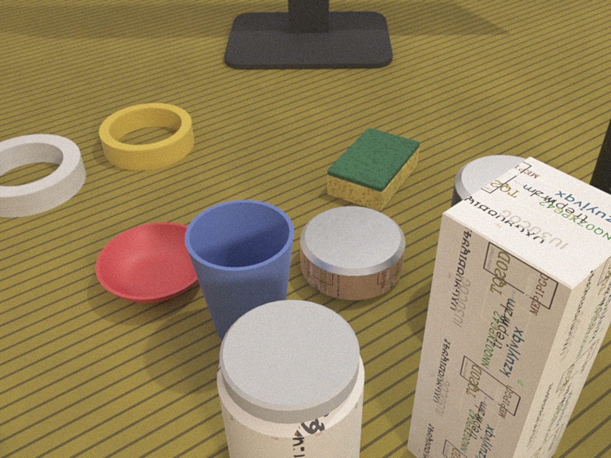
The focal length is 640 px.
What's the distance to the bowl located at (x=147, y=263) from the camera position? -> 54.3 cm
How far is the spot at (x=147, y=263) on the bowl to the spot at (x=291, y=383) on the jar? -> 26.2 cm
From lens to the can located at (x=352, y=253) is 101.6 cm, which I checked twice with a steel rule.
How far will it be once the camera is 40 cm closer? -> 61.6 cm
